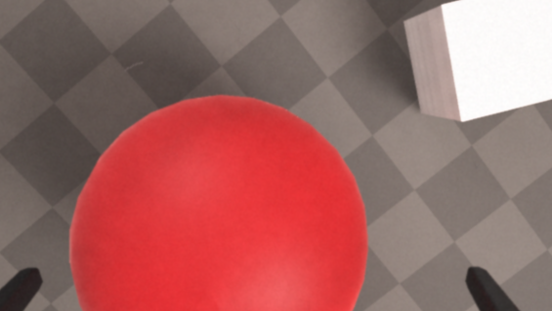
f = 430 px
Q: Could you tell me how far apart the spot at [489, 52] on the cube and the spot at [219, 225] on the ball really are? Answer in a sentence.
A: As the crow flies, the spot at [489, 52] on the cube to the spot at [219, 225] on the ball is 8.6 centimetres.
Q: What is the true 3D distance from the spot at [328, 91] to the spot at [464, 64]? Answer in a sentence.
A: In the real scene, the spot at [328, 91] and the spot at [464, 64] are separated by 4.6 centimetres, point to point.
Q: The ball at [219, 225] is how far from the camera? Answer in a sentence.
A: The depth at the ball at [219, 225] is 8 centimetres.
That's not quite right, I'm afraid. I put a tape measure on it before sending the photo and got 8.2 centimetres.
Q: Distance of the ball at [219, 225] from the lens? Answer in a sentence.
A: Along the camera's viewing axis, the ball at [219, 225] is 8.2 centimetres out.
